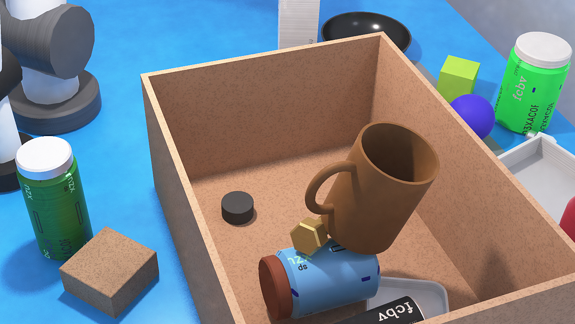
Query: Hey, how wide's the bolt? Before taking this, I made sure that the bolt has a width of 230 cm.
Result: I think there's been a mix-up: it looks like 3.8 cm, not 230 cm.
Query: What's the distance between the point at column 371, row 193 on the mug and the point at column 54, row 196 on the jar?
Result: about 32.7 cm
